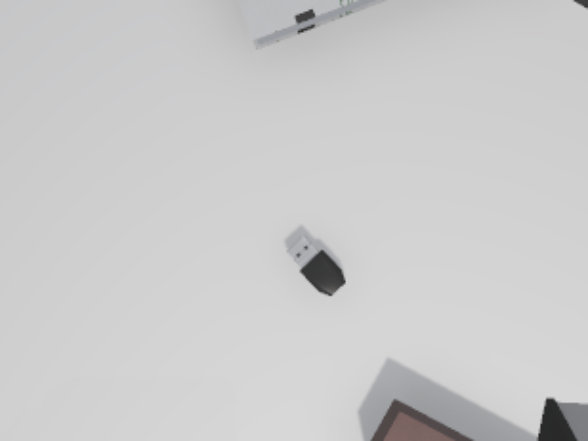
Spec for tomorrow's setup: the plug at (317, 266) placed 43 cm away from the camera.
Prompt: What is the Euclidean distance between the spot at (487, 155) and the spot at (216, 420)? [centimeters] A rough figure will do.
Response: 20

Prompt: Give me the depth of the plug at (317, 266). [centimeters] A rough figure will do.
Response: 39

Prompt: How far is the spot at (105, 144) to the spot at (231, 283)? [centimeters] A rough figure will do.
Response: 10

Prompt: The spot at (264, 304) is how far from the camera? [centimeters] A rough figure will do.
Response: 40

